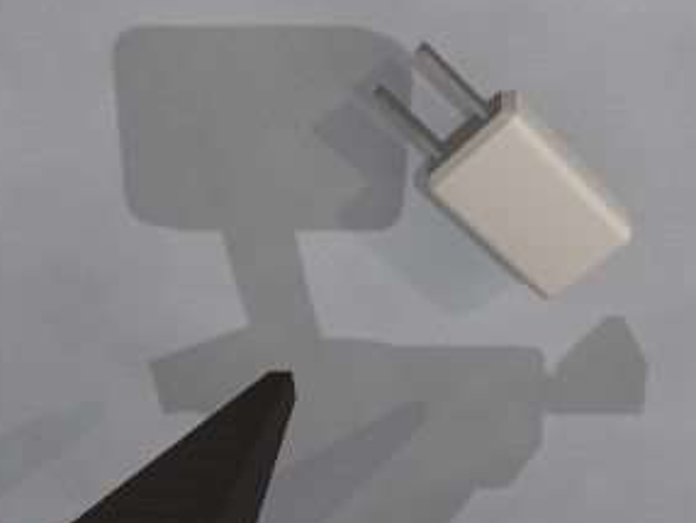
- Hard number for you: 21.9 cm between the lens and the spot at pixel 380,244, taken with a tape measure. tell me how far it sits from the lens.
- 21.9 cm
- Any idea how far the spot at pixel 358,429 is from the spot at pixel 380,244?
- 7.5 cm
